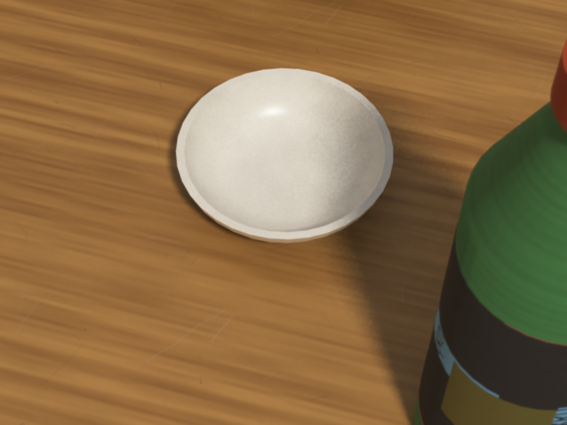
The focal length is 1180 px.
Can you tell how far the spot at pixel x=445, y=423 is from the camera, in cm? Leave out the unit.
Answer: 35.3
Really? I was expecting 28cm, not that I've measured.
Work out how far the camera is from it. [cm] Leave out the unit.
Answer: 35.3
